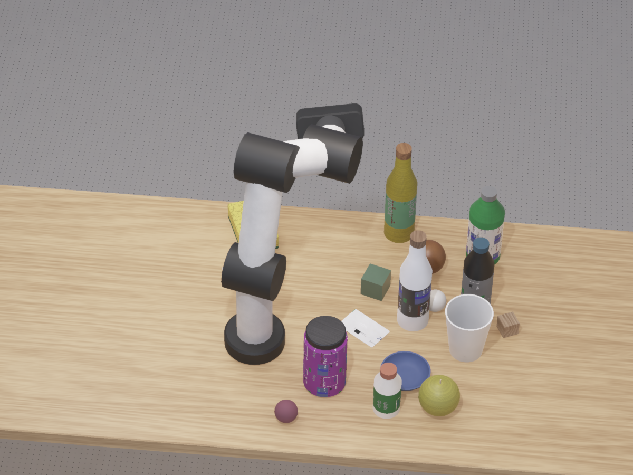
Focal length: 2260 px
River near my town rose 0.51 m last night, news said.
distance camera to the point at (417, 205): 5.37 m
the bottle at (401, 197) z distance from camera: 4.34 m
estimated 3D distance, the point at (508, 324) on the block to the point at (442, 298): 0.13 m
